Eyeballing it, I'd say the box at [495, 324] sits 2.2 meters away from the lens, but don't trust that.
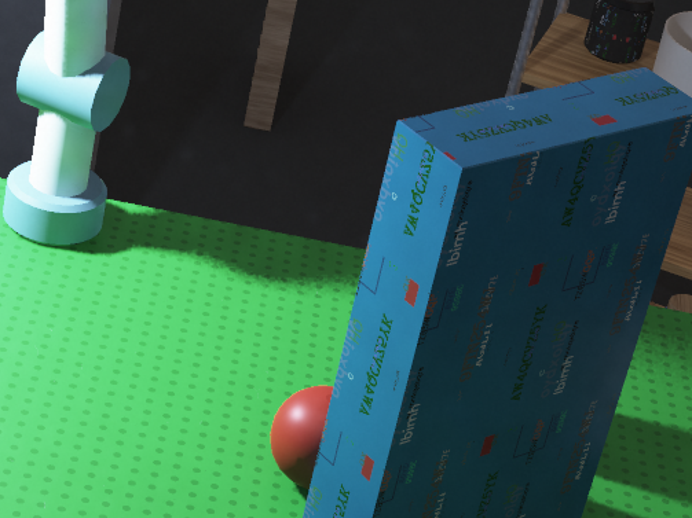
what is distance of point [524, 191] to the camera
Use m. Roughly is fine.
1.3

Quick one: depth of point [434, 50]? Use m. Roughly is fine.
4.2

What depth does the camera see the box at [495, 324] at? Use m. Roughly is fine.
1.3

